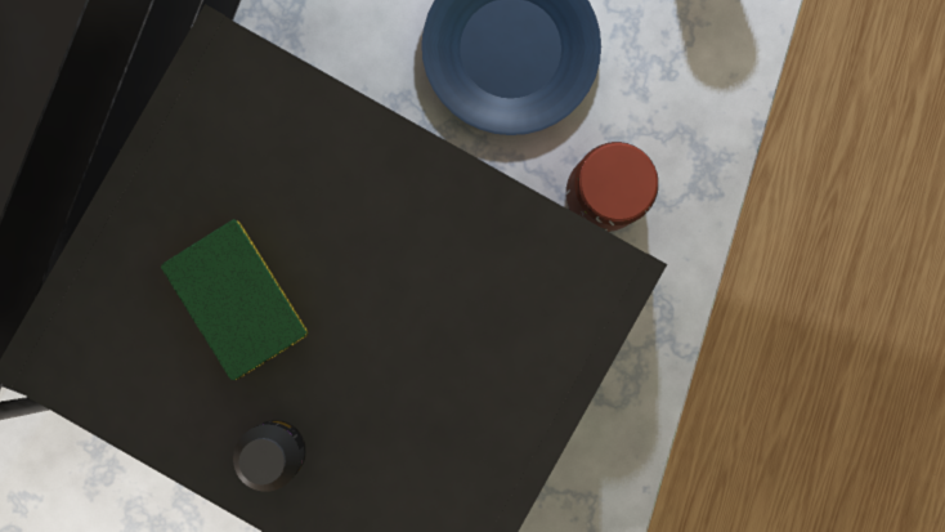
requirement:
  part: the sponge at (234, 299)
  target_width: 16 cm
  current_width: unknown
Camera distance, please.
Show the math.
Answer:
Actual span ≈ 6.4 cm
Endpoints: (195, 324), (272, 276)
Span in pixels = √((272 - 195)² + (324 - 276)²) = 91 px
Focal length ≈ 1910 px
Depth = focal length · actual span / span in pixels = 1910 · 6.4 / 91 = 134.3 cm
